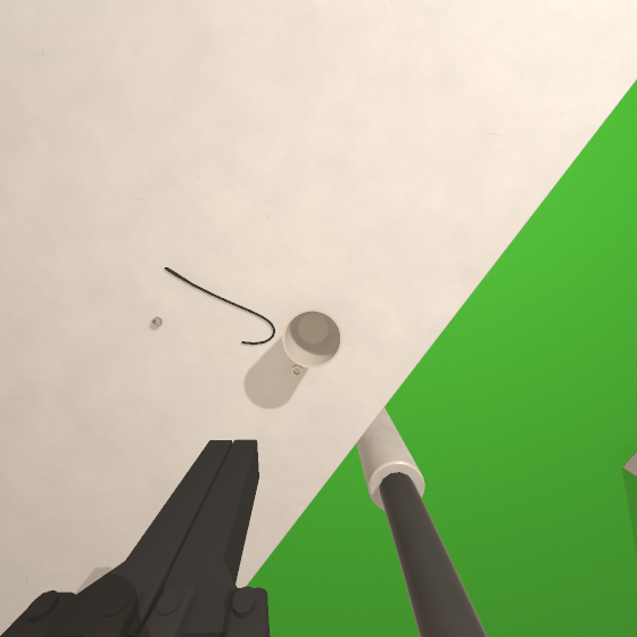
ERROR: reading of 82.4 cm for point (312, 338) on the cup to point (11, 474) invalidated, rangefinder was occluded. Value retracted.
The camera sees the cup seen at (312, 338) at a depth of 41.5 cm.
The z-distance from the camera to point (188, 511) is 8 cm.
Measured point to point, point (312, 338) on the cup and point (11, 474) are 54 cm apart.
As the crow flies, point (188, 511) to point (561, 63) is 62.8 cm.
